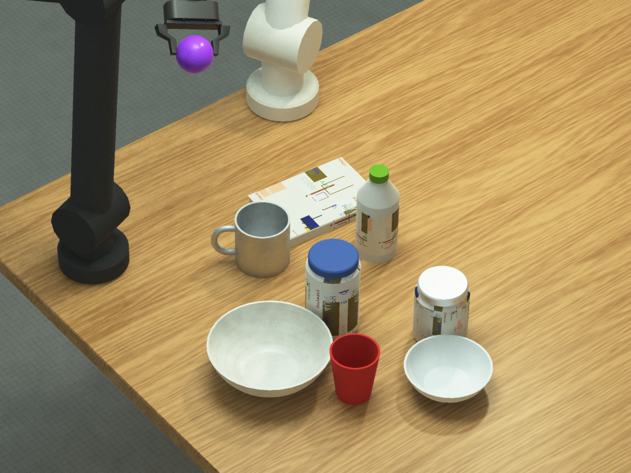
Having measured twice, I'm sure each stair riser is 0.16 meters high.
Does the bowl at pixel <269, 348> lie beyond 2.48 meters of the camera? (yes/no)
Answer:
yes
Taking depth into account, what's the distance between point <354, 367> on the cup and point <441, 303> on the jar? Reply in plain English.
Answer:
I'd say 0.16 meters.
